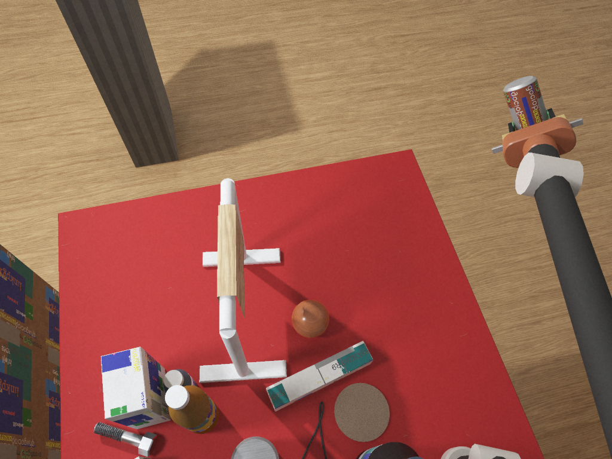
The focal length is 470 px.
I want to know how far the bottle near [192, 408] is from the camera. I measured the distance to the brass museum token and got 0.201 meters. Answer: It's roughly 0.69 meters from the lens.
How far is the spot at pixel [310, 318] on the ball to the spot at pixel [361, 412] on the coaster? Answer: About 0.193 meters apart.
